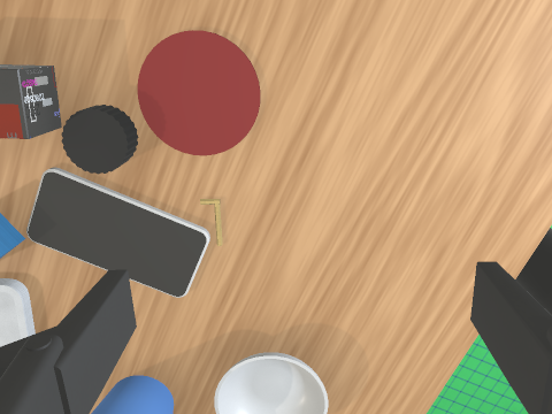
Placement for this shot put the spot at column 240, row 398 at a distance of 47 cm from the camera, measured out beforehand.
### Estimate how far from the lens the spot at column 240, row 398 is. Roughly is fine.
47 cm.

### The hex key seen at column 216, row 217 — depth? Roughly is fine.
About 42 cm.

